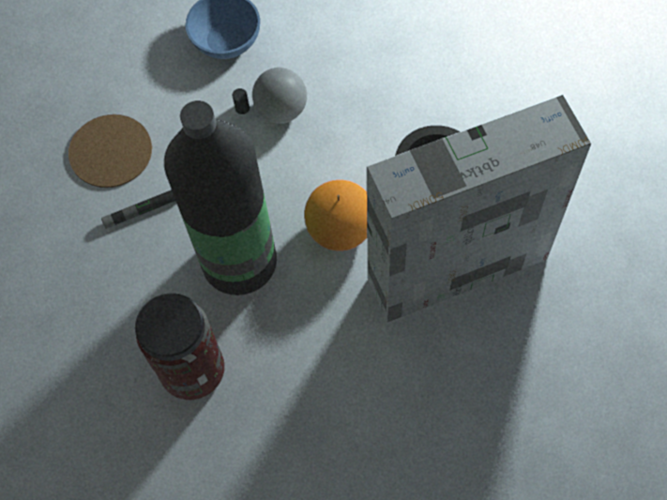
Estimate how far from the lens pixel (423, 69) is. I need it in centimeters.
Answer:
129.5 centimeters
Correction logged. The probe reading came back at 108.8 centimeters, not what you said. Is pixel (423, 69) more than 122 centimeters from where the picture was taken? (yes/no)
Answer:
no
